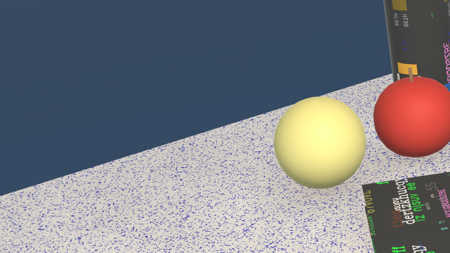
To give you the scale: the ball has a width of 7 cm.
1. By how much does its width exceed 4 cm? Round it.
3 cm
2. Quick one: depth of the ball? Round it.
roughly 126 cm
